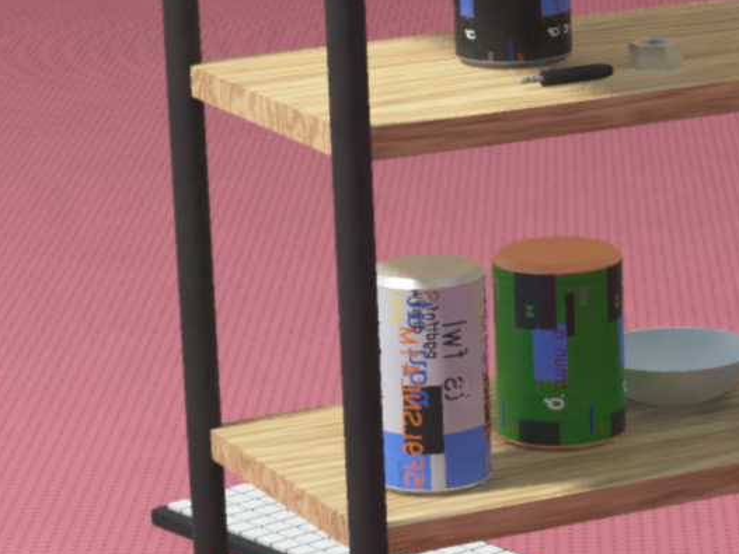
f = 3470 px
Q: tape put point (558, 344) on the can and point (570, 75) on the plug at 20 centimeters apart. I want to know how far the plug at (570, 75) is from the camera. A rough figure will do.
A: Around 236 centimeters
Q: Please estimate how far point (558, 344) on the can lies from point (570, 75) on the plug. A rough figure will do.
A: 20 centimeters
